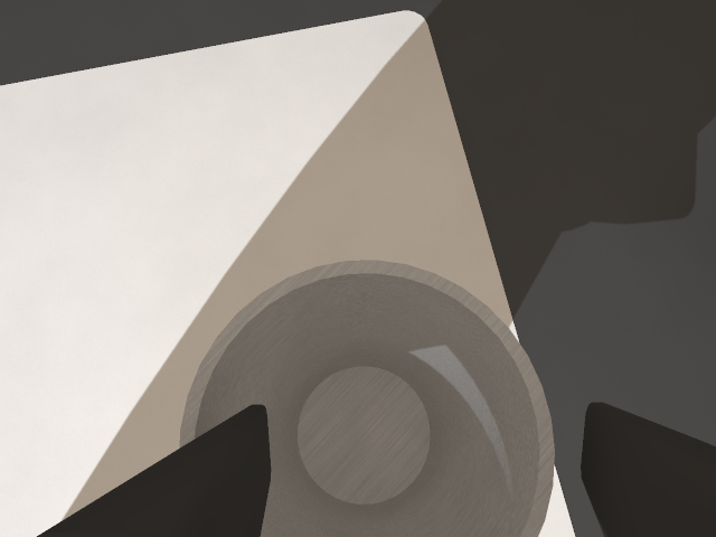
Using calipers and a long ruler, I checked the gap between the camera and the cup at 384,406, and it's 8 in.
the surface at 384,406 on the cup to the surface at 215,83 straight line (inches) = 5.8
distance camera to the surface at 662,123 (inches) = 9.3
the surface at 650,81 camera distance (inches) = 9.5
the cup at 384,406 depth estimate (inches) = 8
